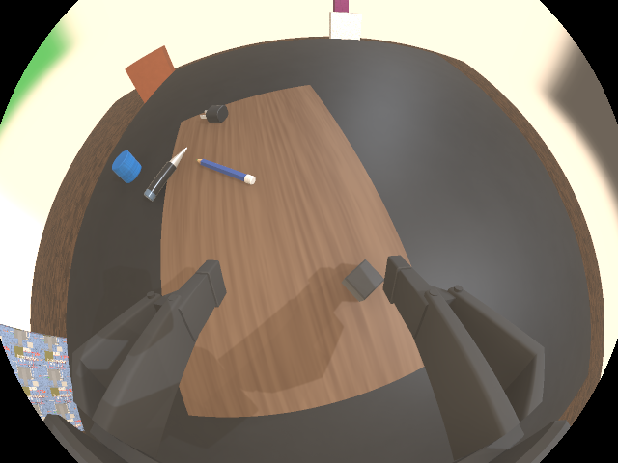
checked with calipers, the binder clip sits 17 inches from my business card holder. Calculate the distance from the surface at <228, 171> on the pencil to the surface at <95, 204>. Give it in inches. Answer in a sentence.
From the surface at <228, 171> on the pencil to the surface at <95, 204> it is 12 inches.

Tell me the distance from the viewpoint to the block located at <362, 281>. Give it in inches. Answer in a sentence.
The distance from the camera to the block located at <362, 281> is 5.5 inches.

